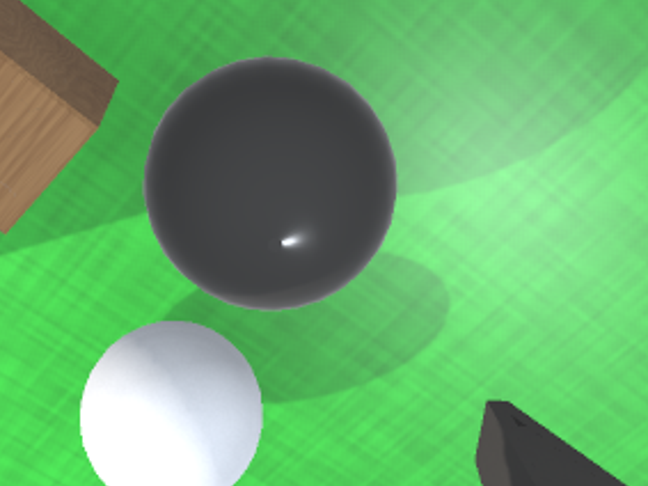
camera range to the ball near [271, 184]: 180 mm
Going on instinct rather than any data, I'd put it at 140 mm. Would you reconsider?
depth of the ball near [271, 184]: 180 mm
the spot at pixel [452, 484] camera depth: 318 mm
